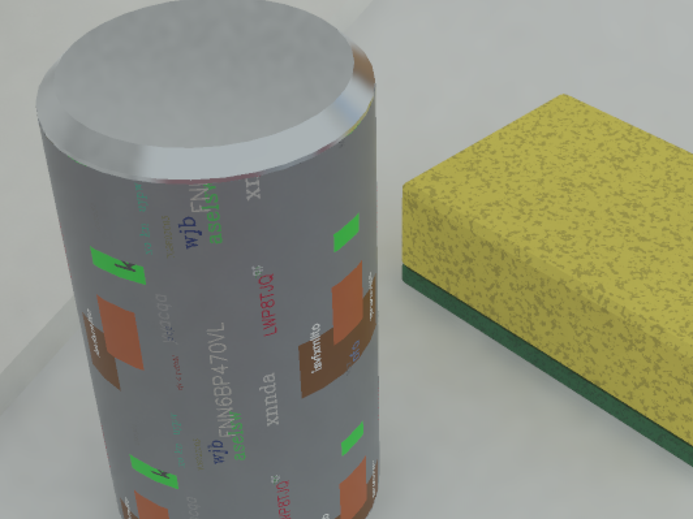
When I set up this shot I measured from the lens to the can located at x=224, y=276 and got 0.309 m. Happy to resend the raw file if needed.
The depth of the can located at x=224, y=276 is 0.309 m.
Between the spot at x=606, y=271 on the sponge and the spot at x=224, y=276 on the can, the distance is 0.168 m.
